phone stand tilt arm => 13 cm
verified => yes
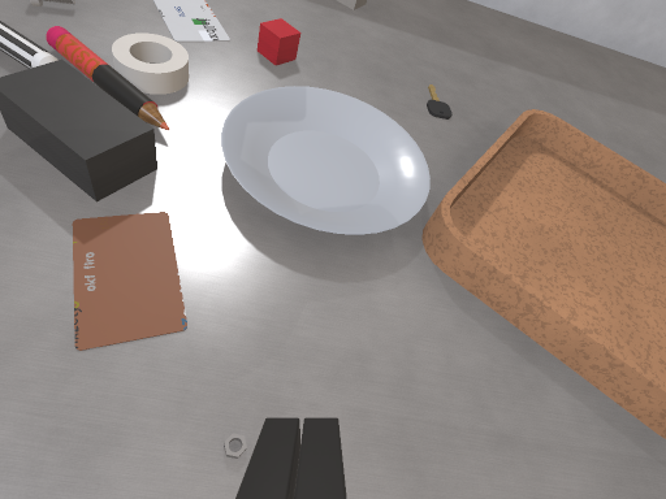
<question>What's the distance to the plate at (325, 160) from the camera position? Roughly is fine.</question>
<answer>34 cm</answer>
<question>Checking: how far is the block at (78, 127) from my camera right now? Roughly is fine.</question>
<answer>25 cm</answer>
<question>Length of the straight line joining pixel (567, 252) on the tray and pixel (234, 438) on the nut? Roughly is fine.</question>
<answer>30 cm</answer>
